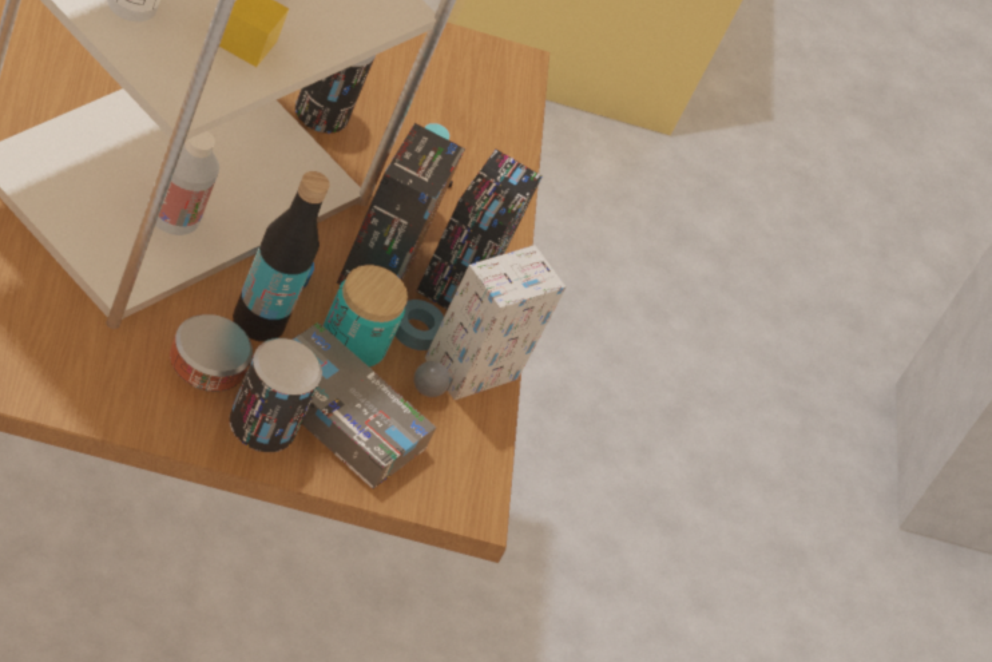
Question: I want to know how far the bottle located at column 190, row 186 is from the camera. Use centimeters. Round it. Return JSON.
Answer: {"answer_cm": 325}

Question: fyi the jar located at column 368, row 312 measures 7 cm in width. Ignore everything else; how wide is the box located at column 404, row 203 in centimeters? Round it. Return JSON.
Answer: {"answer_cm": 6}

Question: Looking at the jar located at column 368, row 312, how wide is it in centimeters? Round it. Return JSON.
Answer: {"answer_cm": 7}

